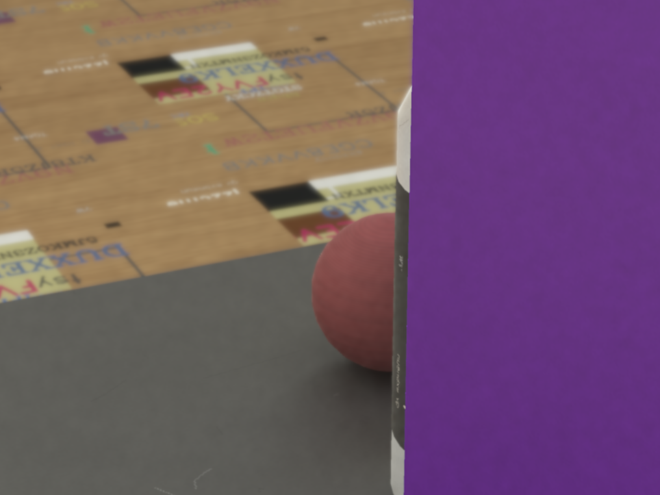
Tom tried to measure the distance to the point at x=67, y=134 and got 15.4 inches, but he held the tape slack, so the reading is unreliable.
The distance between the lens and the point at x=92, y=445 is 22.6 inches.
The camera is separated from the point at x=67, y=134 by 101.5 inches.
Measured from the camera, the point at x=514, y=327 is 16.8 inches away.
